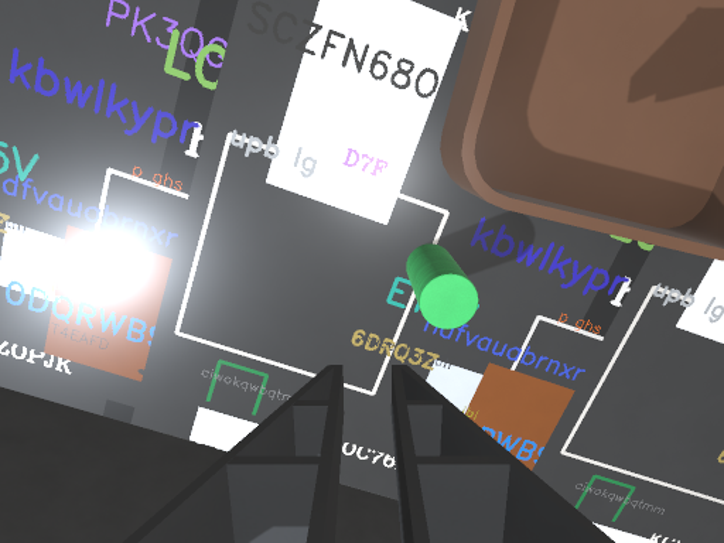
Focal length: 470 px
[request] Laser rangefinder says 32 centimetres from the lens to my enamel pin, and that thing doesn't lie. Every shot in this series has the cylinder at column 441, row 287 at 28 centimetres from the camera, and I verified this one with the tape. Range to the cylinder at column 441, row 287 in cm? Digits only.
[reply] 28
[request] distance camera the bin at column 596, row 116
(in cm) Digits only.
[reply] 32.7
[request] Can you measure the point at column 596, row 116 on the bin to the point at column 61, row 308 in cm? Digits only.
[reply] 41.6
